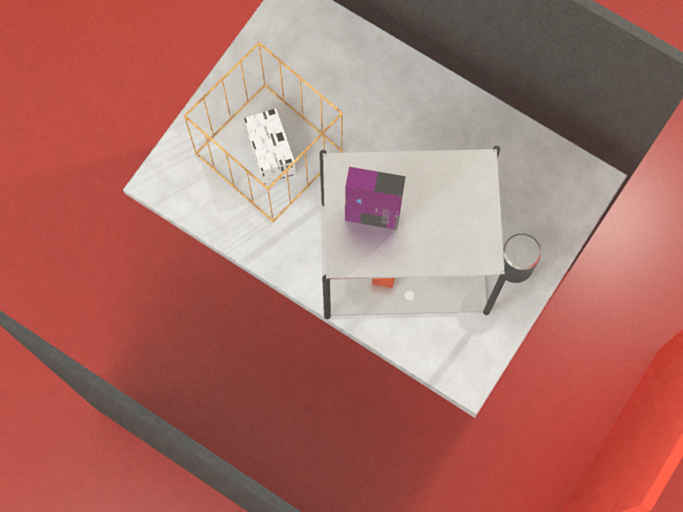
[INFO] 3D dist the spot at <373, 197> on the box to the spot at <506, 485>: 4.9 ft
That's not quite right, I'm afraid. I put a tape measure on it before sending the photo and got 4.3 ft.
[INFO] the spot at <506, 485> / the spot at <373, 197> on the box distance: 4.3 ft
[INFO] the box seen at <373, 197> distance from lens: 6.2 ft
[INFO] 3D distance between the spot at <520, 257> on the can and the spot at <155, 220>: 4.1 ft
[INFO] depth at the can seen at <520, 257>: 7.2 ft
